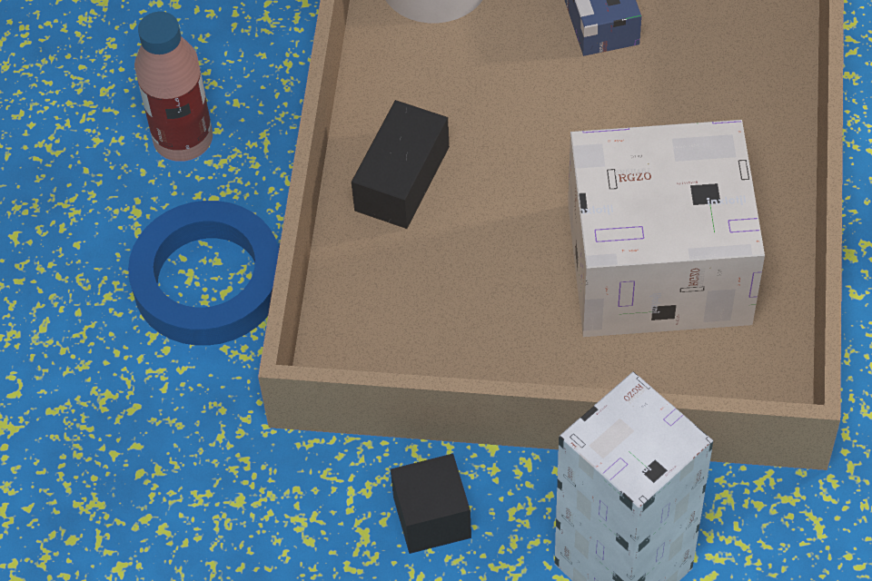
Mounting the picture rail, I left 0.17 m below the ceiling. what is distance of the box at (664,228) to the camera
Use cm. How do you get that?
Real span ≈ 13.9 cm
Edges: (572, 234), (758, 221)
Span in pixels = √((758 - 572)² + (234 - 221)²) = 186 px
Focal length ≈ 2200 px
Distance = focal length × real span / span in pixels = 2200 × 13.9 / 186 = 164.4 cm
